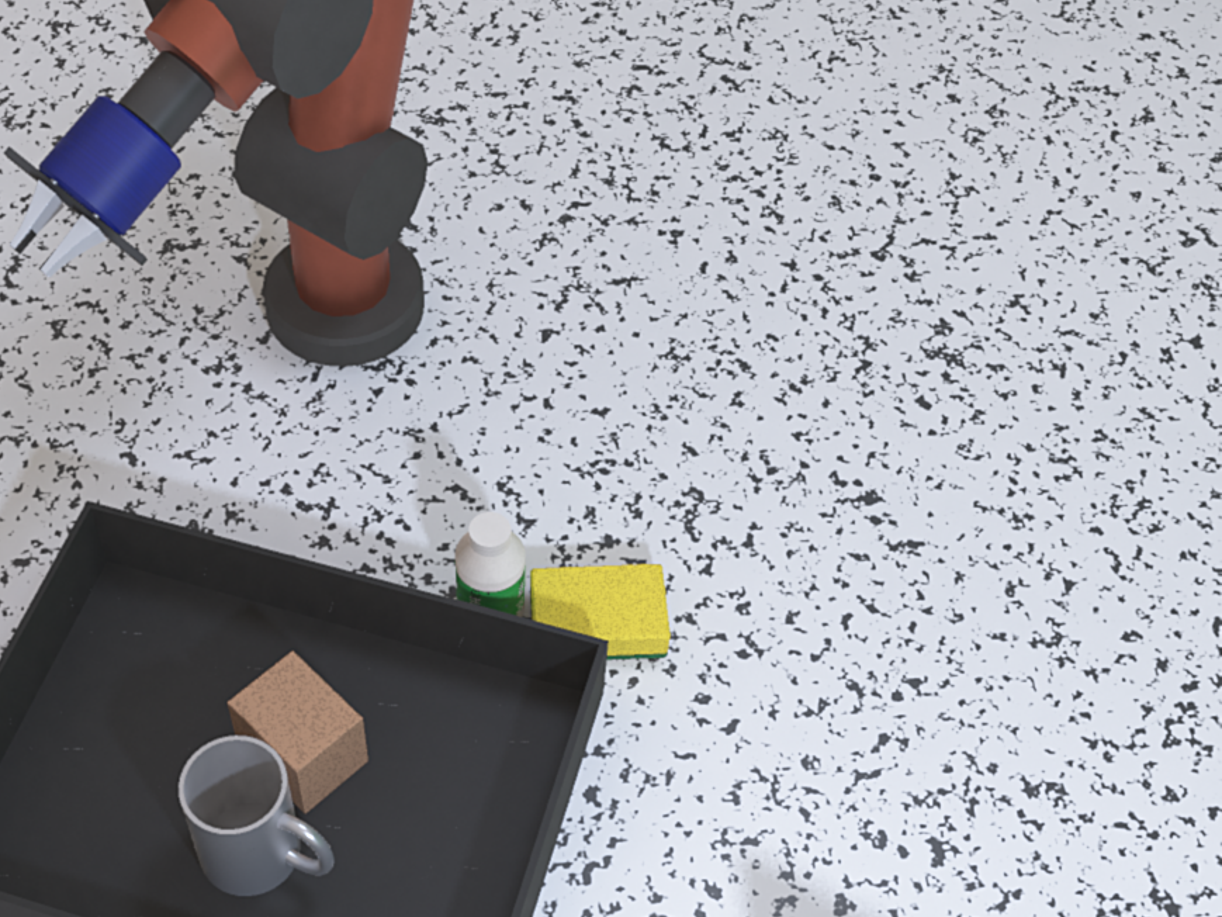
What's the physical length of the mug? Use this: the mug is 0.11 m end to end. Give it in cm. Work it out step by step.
Physical size = 11.0 cm, as given
No estimate is needed, so the answer is 11.0 cm.
